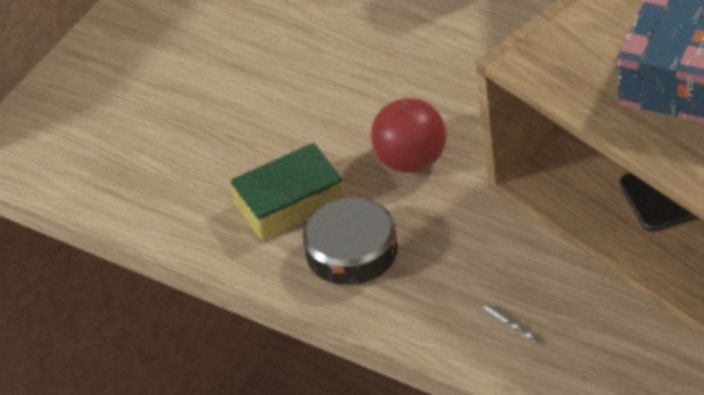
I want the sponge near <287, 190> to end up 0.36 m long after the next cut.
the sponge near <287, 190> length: 0.09 m
